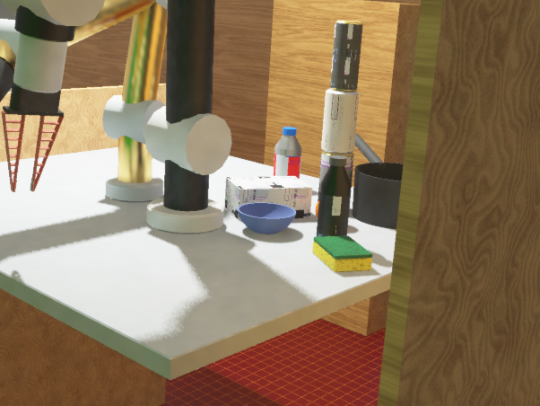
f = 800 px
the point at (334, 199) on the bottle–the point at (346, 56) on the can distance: 324 millimeters
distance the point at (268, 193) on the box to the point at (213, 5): 368 millimeters
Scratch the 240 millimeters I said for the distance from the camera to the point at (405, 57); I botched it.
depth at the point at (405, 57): 2812 millimeters
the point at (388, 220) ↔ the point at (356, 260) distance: 273 millimeters
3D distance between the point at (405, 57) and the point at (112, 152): 1226 millimeters
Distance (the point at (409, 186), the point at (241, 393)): 1988 millimeters
